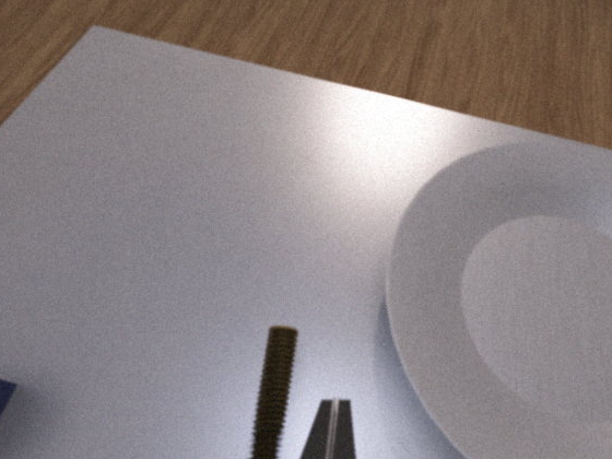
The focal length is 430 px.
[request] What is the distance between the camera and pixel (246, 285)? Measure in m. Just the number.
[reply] 0.256
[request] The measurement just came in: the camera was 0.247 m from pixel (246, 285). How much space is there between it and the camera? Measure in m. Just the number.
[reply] 0.247
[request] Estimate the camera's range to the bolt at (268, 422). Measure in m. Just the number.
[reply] 0.194
